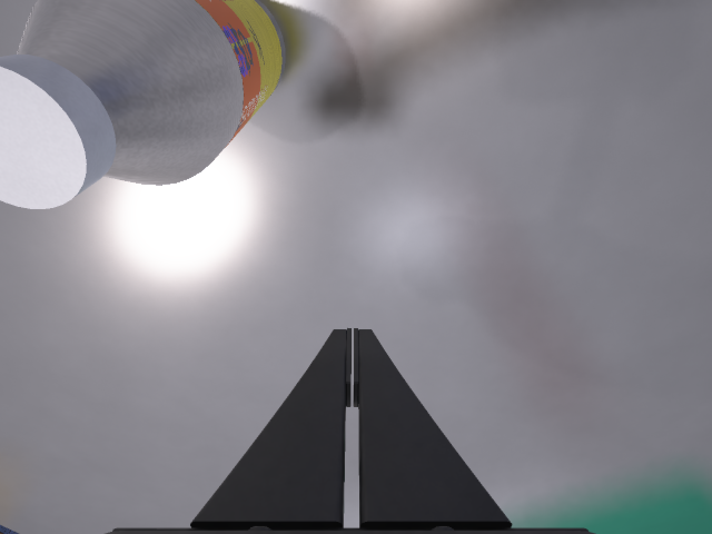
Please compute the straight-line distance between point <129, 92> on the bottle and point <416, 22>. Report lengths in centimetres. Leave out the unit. 18.3
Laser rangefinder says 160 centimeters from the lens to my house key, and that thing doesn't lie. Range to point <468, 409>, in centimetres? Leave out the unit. 41.1
